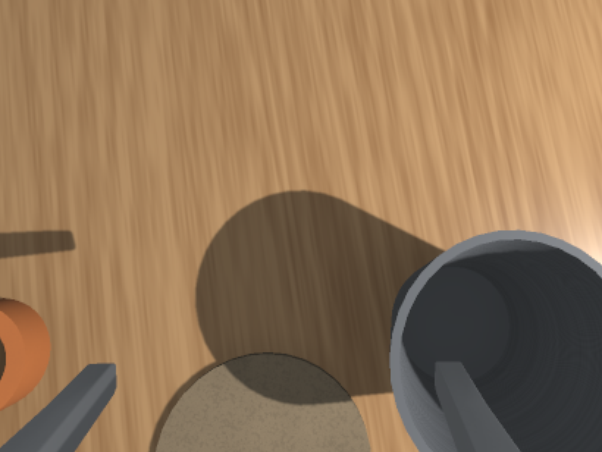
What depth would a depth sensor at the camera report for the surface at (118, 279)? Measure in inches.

9.3in

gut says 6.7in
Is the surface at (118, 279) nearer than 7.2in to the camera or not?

no

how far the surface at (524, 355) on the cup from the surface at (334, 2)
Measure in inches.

7.4in

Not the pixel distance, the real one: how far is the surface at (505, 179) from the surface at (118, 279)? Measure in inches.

7.5in

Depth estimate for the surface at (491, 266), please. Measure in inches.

8.1in

